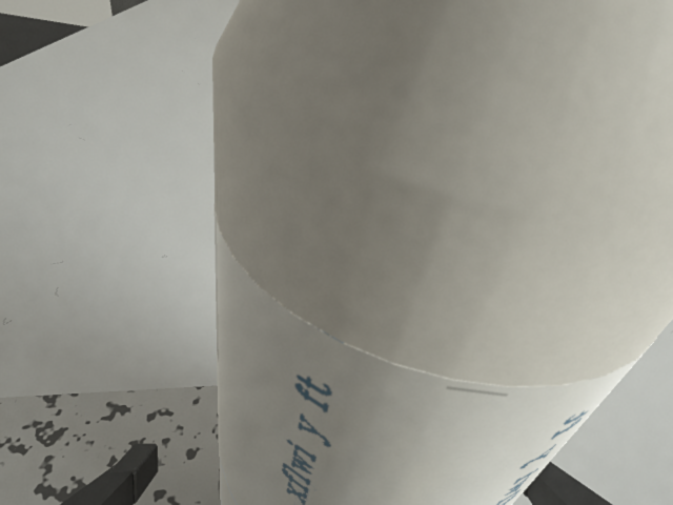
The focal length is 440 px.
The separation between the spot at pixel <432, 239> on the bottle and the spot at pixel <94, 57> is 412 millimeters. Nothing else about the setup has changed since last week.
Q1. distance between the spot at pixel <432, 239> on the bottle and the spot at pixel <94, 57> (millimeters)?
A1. 412 millimeters

